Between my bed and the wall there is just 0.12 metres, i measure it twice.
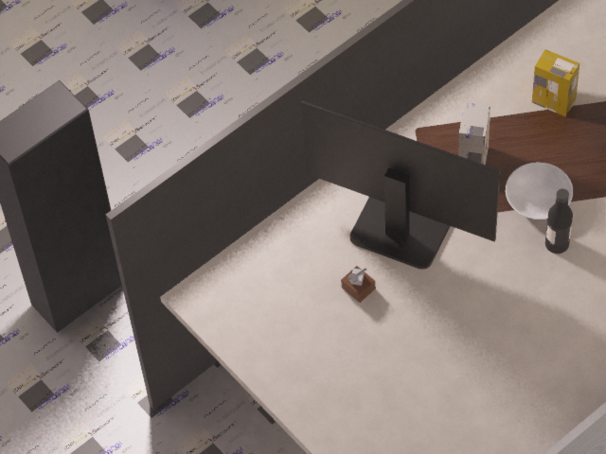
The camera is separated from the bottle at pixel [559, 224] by 5.22 metres.
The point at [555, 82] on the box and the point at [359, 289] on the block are 0.74 metres apart.
